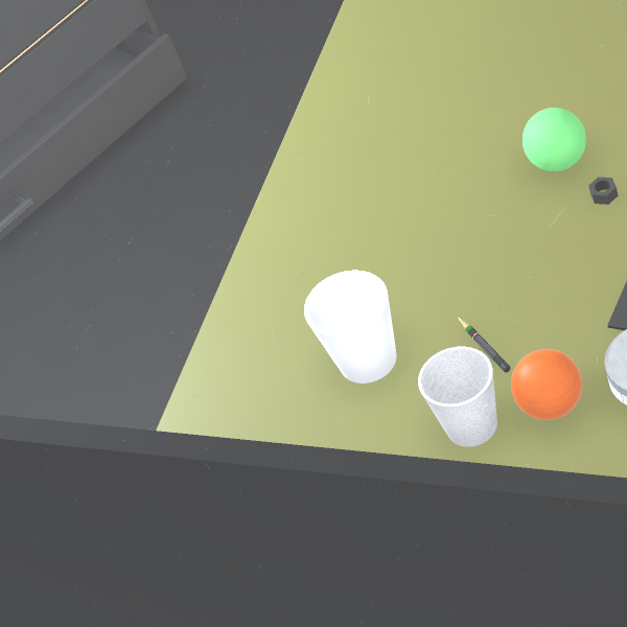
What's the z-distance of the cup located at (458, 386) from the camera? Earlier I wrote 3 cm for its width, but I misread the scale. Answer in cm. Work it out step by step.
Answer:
Actual size ≈ 6.3 cm
Edge pixels: (427, 400), (494, 394)
Size in the image = sqrt((494 - 427)^2 + (400 - 394)^2) = 67 px
Focal length ≈ 1890 px
Depth = focal length * actual size / size in the image = 1890 * 6.3 / 67 = 177.7 cm
